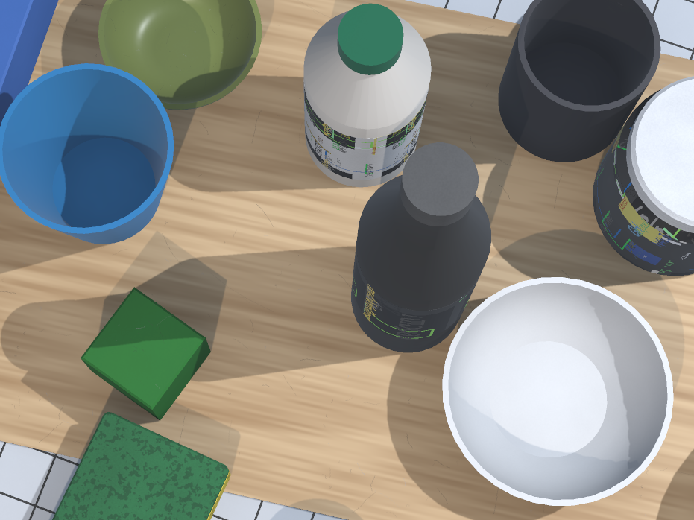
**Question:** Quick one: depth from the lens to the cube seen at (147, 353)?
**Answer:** It's 0.801 m away.

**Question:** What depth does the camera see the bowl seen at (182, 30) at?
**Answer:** Maybe 0.883 m.

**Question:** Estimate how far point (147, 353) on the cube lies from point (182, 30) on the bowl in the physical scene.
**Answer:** ~0.192 m

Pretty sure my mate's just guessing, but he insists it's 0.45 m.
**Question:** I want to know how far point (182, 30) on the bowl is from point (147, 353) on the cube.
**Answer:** Just about 0.192 m.

